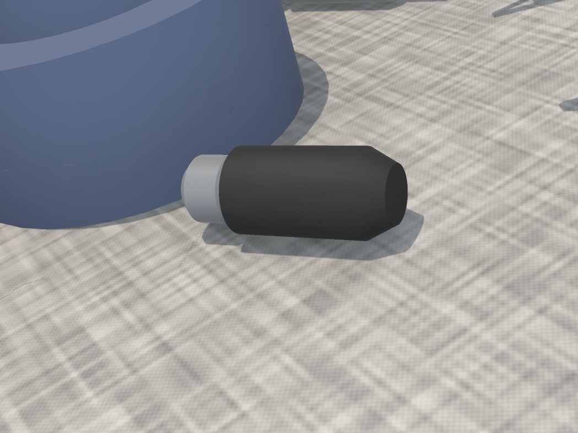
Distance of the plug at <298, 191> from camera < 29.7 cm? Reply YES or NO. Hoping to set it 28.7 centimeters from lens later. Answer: YES
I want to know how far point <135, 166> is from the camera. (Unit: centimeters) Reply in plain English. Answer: 24.2 cm, roughly.
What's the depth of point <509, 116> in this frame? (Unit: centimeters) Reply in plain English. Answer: The camera is 24.4 cm from point <509, 116>.
